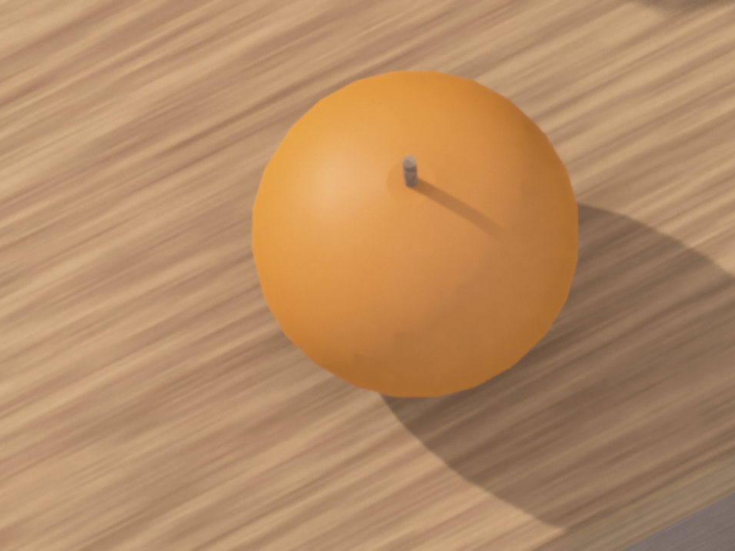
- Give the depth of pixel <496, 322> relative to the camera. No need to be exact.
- Around 65 centimetres.
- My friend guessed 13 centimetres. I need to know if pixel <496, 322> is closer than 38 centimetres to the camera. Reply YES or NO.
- NO
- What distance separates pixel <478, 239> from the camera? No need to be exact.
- 64 centimetres, roughly.
